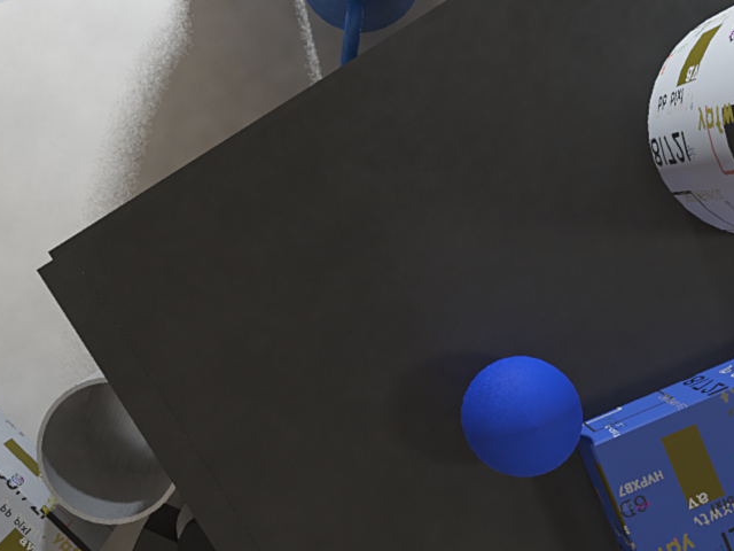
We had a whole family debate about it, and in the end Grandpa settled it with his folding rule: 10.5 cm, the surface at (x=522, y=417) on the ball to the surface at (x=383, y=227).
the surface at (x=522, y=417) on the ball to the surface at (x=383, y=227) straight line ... 10.5 cm.
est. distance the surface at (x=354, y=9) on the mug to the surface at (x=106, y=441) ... 39.4 cm.
